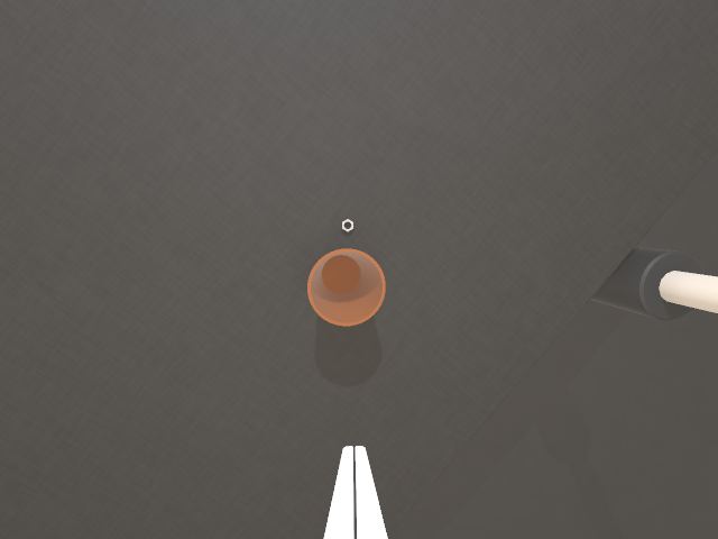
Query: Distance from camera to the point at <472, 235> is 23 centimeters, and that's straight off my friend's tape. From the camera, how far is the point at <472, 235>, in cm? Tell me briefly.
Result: That's 23 centimeters.
